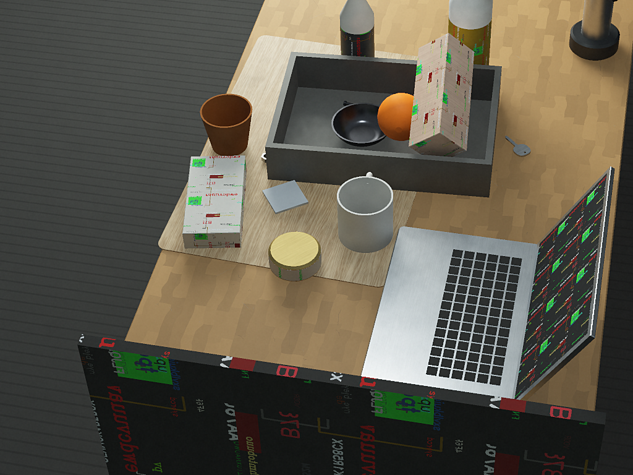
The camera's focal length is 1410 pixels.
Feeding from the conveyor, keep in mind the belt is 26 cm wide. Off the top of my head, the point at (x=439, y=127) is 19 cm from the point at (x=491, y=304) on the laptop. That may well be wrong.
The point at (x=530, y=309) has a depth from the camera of 217 cm.
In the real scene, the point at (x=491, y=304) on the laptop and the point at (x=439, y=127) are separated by 32 cm, point to point.
